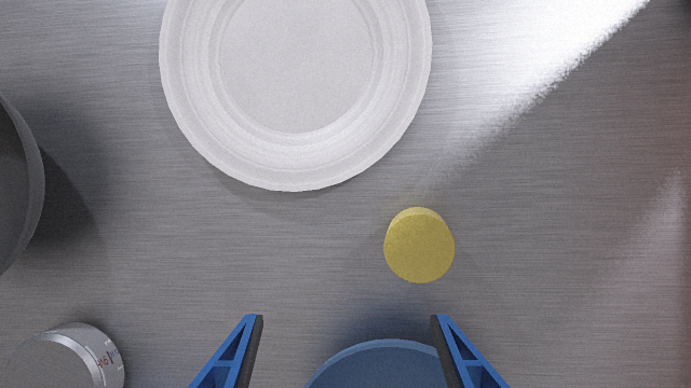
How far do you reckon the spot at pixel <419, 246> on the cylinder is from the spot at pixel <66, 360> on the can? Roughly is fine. 28 cm.
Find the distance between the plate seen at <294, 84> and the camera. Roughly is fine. 35 cm.
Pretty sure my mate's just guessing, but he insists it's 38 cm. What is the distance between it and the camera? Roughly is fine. 35 cm.
